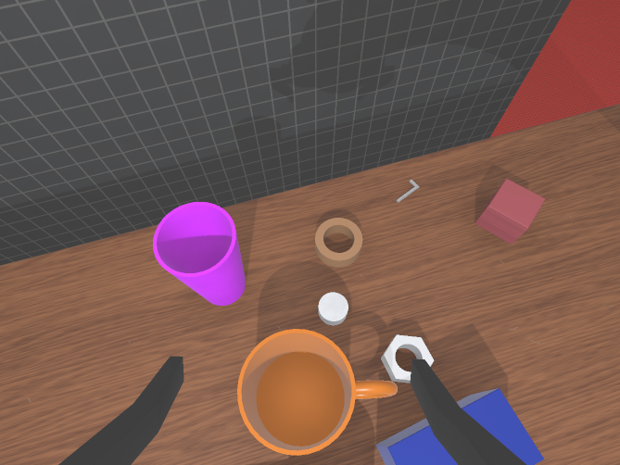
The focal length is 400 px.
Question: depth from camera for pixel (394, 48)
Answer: It's 71.1cm away.

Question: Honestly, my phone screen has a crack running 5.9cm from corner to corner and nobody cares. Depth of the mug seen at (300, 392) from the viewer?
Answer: Estimated at 36.8cm.

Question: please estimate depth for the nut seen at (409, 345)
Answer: It's roughly 37.3cm from the lens.

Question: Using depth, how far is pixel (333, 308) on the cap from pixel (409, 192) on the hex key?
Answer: Estimated: 16.5cm.

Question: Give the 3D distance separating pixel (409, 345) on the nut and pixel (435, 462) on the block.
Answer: It comes to 10.4cm.

